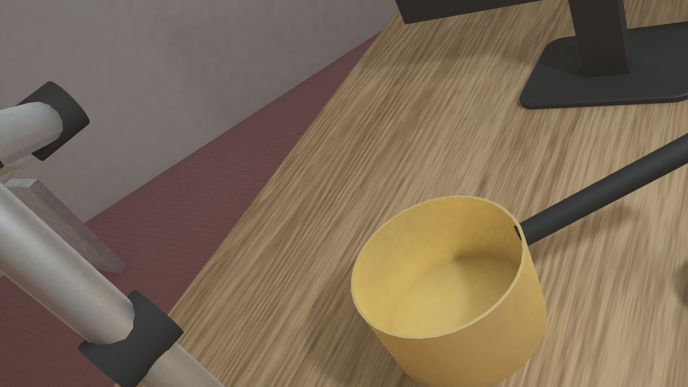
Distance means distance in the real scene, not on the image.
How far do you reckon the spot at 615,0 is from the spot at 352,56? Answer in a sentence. Between the spot at 615,0 and the spot at 352,56, the distance is 112.1 inches.
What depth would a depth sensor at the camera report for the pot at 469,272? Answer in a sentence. The camera is separated from the pot at 469,272 by 23.5 inches.
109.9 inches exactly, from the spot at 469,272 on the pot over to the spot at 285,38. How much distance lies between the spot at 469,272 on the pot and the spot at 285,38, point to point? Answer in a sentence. Measured in 3D, the distance from the spot at 469,272 on the pot to the spot at 285,38 is 109.9 inches.
